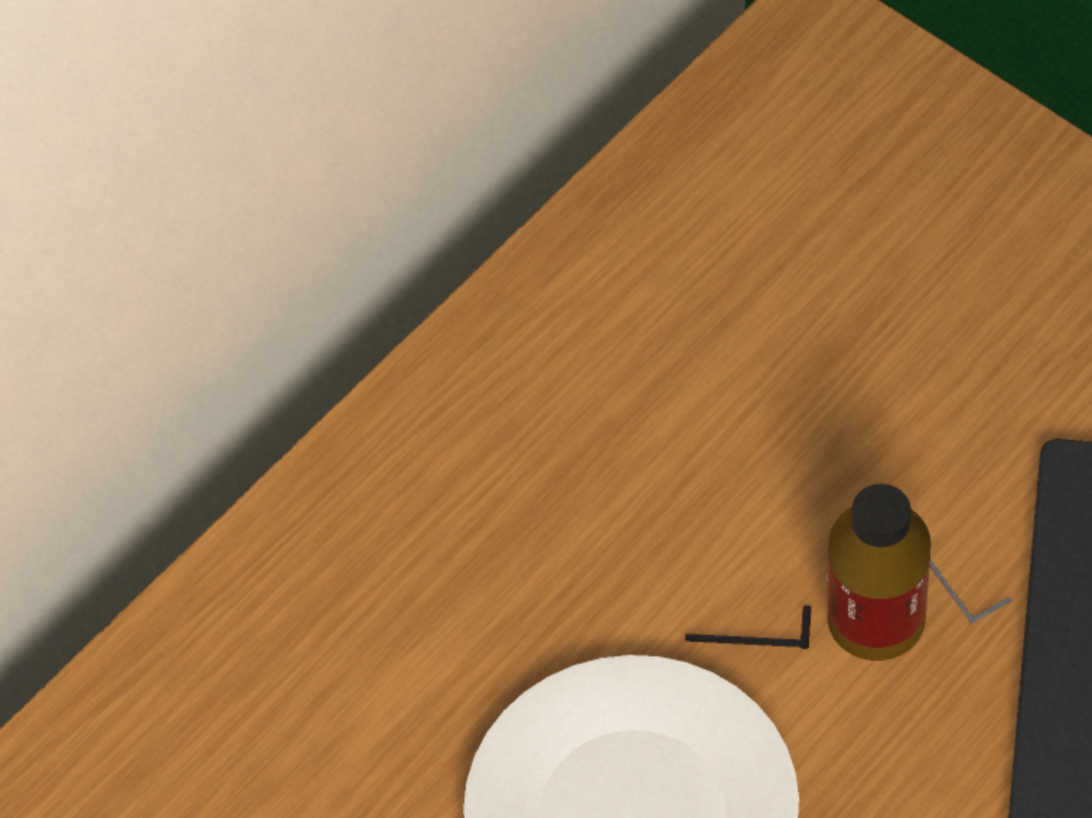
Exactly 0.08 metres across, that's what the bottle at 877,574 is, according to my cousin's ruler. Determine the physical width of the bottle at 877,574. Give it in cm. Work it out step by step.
Actual size = 8.0 cm (from the question)
So the width is 8.0 cm.
